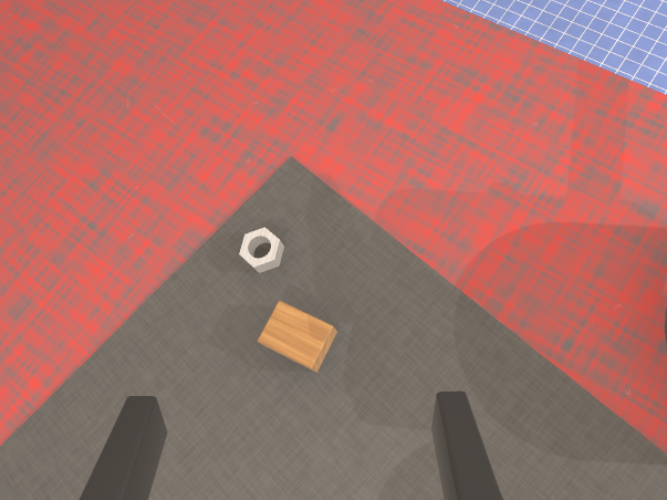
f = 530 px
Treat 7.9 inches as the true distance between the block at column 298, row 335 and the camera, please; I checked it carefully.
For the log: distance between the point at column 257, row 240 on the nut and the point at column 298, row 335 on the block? 1.9 inches
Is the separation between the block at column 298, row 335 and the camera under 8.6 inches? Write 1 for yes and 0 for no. 1
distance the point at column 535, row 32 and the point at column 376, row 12 27.9 inches
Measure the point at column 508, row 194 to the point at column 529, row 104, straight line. 1.8 inches
